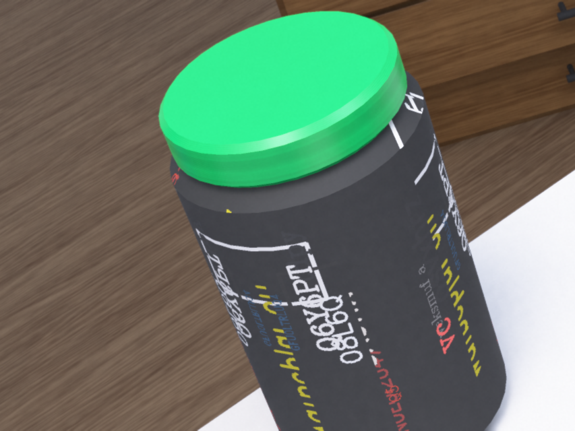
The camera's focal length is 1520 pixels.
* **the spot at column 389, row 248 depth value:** 0.432 m.
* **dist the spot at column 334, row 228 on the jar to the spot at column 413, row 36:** 1.541 m.
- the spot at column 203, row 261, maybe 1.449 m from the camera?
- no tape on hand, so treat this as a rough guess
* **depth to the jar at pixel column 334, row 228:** 0.422 m.
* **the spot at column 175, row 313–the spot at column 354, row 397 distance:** 1.564 m.
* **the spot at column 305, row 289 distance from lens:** 0.434 m.
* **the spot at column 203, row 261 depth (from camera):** 2.087 m.
